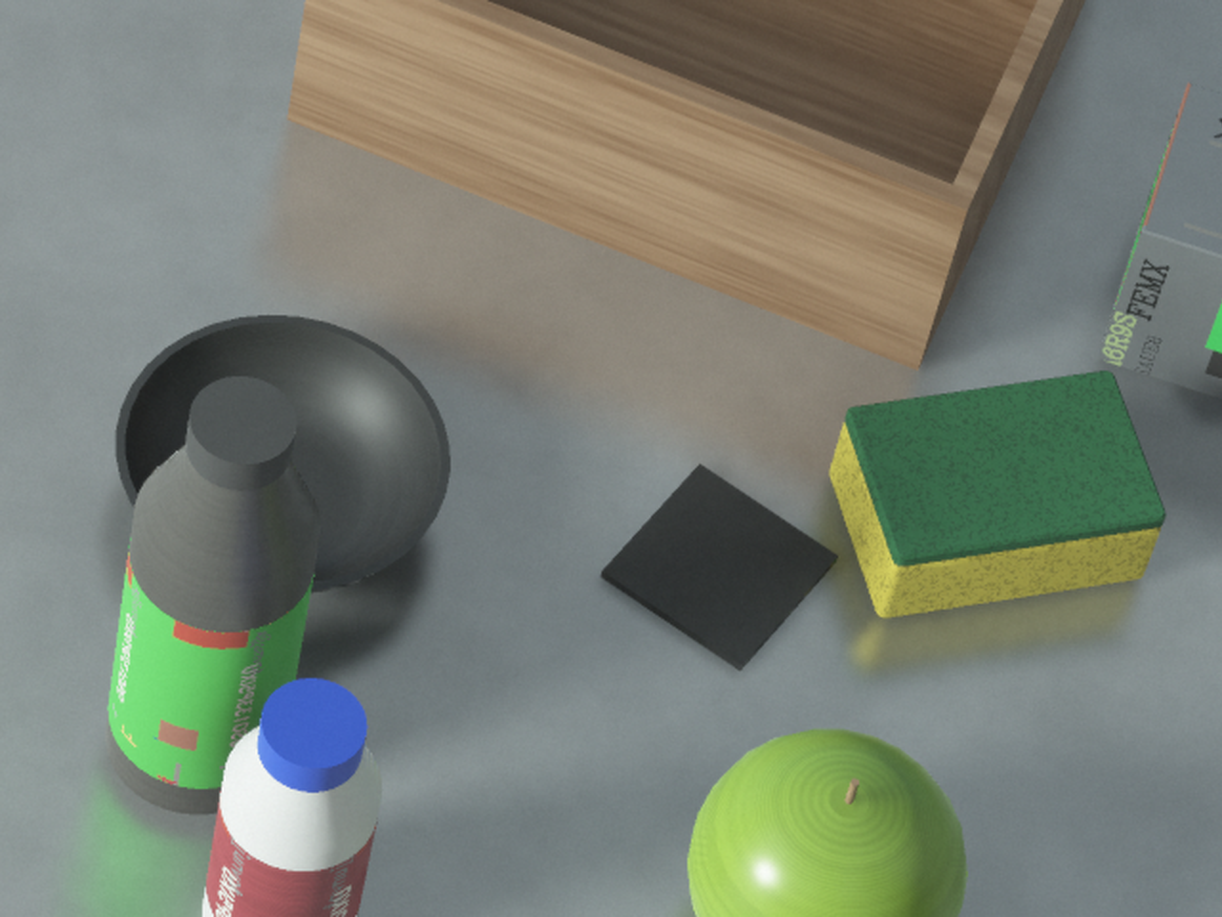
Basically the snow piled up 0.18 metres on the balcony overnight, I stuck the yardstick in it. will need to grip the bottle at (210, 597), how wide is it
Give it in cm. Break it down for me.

Distance ≈ 173.6 cm
Edge pixels: (124, 582), (305, 608)
Size in pixels = √((305 − 124)² + (608 − 582)²) = 183 px
Focal length ≈ 6050 px
True size = distance × size in pixels ÷ focal length = 173.6 × 183 ÷ 6050 = 5.3 cm
